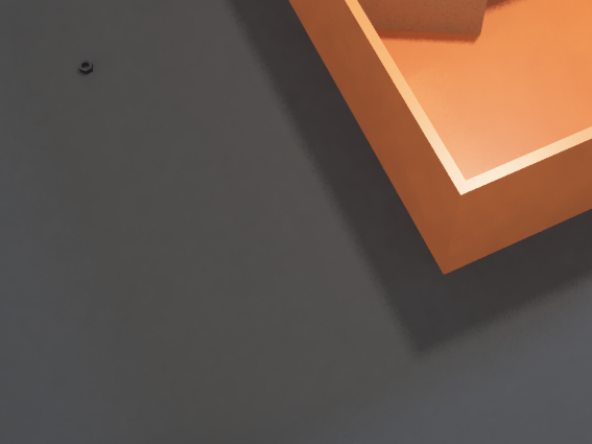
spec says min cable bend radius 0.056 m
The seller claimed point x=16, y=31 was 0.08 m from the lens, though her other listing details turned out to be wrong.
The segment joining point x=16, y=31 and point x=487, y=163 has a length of 0.389 m.
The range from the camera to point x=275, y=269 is 0.693 m.
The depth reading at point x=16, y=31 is 0.797 m.
